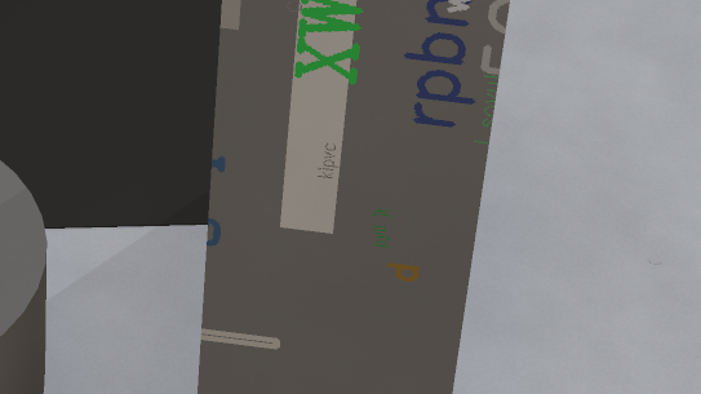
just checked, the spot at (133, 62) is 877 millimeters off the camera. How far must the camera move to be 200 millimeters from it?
That would be 677 millimeters.

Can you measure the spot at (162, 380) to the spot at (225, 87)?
221 millimeters

